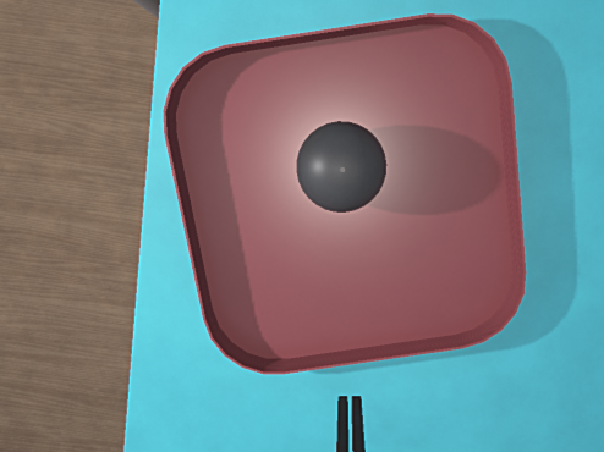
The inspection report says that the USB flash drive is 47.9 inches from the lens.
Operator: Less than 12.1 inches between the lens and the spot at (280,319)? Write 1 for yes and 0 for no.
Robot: 0
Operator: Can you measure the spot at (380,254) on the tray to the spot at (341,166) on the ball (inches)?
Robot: That's roughly 4.5 inches.
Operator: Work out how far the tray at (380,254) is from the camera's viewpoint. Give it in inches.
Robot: Roughly 17.7 inches from the viewpoint.
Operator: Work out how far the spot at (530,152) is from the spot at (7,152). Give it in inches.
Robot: Just about 53.5 inches.
